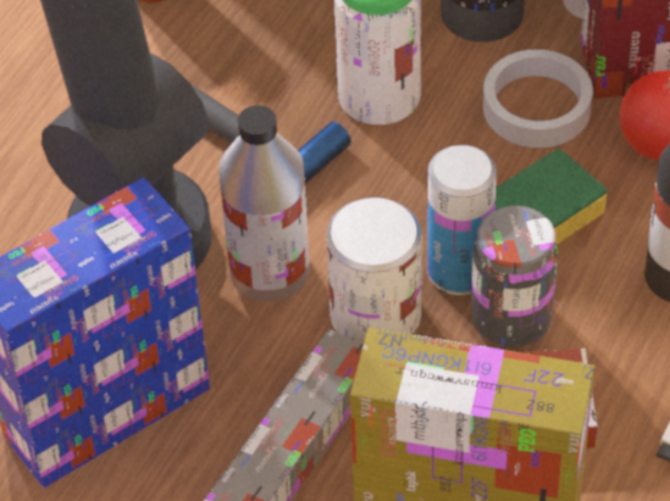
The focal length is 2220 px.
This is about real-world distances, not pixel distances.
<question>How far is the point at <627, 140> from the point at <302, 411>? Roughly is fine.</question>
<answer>0.4 meters</answer>
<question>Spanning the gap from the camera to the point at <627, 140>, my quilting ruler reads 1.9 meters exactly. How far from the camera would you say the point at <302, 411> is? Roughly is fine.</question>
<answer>1.7 meters</answer>
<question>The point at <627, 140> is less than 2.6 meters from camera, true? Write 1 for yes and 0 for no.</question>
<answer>1</answer>
